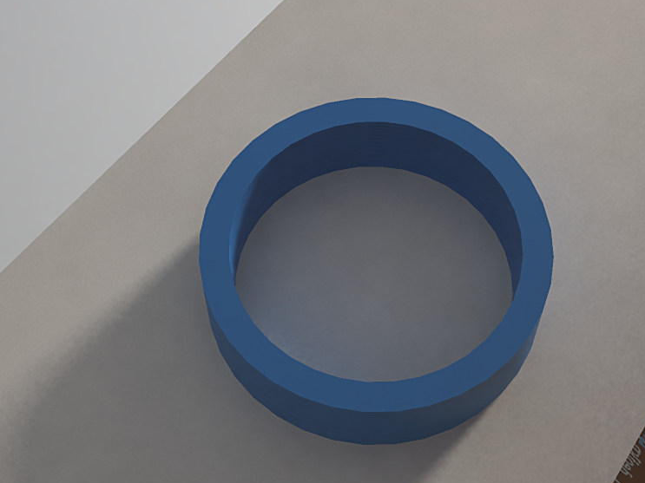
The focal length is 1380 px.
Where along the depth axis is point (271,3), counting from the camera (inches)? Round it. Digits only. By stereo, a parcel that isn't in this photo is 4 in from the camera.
68

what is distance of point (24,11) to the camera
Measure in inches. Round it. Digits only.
68

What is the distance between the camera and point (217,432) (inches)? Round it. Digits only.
14

